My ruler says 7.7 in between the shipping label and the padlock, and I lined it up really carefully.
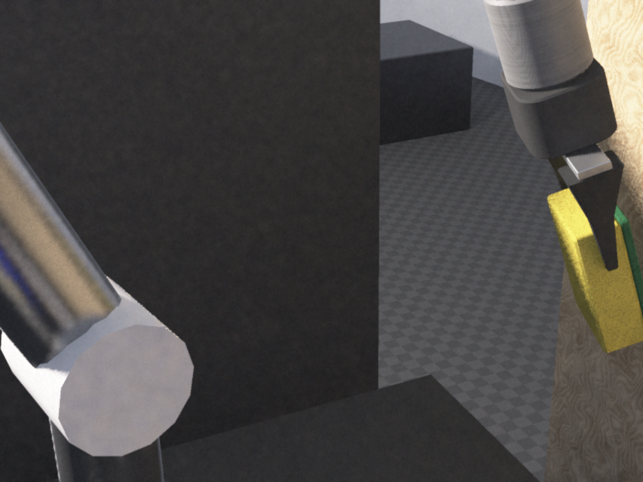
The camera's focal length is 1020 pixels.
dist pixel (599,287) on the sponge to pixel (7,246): 16.3 in
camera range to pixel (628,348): 31.5 in
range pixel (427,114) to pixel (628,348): 104.8 in
